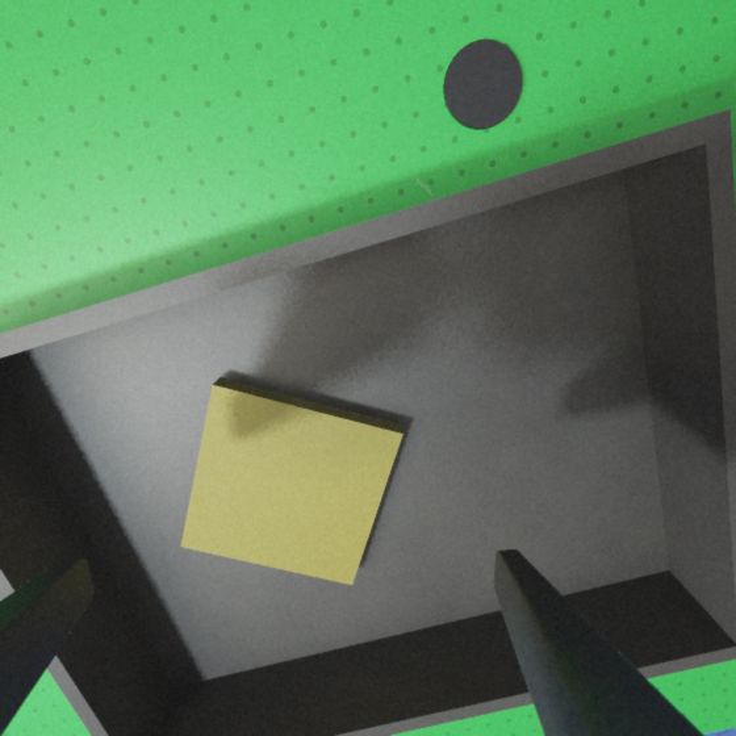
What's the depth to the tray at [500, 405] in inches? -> Roughly 6.3 inches
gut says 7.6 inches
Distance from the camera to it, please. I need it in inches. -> Roughly 6.3 inches
